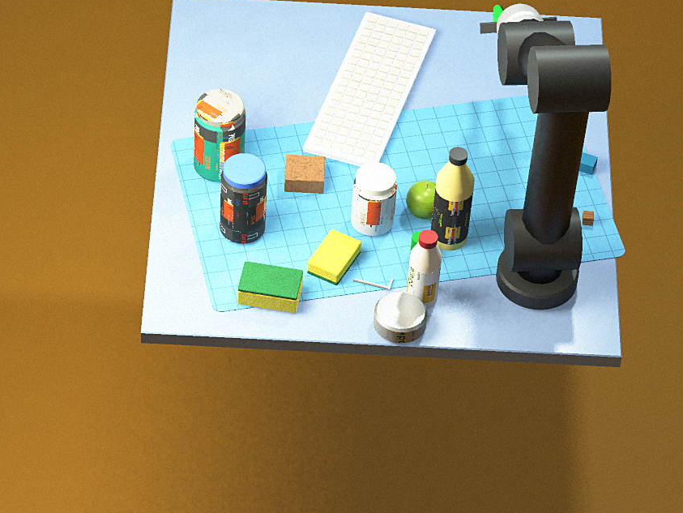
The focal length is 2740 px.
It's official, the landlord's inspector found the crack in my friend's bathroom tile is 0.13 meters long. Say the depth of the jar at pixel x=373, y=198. 4.43 meters.
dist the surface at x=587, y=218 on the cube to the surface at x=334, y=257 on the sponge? 0.44 meters.
